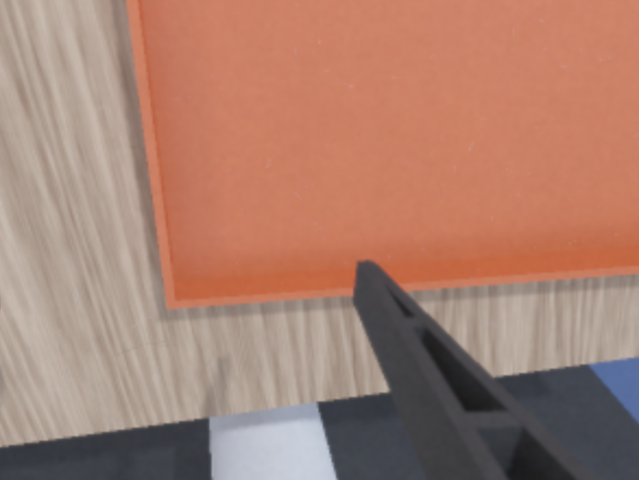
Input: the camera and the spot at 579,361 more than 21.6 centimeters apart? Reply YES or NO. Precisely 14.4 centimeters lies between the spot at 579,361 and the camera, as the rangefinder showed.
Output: NO
